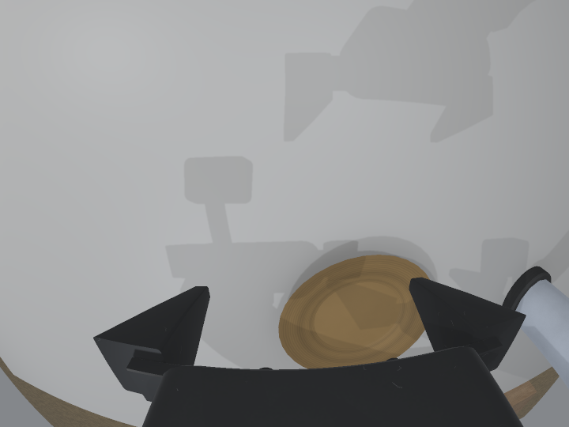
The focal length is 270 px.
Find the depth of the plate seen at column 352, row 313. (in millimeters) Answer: about 239 mm
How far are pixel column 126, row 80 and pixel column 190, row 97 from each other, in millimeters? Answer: about 61 mm
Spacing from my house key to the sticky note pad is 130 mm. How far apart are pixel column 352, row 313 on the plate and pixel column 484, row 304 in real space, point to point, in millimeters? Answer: about 172 mm
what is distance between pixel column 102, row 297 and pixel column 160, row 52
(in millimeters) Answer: about 253 mm
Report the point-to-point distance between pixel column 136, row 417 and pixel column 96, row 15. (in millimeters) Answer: about 589 mm
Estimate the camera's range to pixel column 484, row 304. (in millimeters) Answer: about 79 mm
